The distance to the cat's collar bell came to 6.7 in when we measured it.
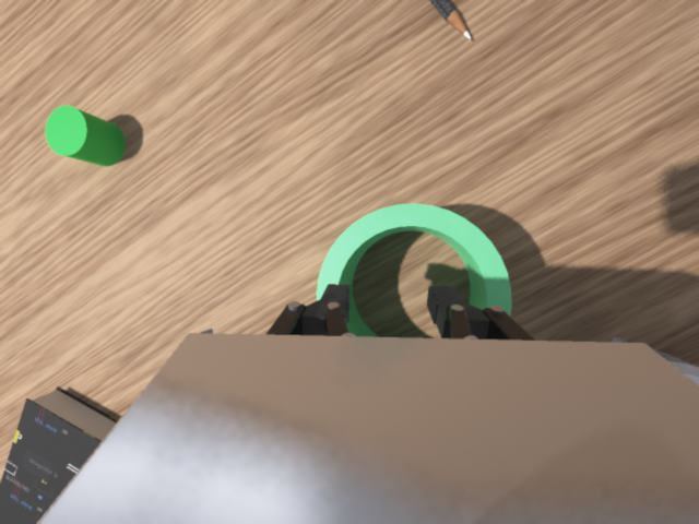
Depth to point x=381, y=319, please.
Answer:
About 8.9 in
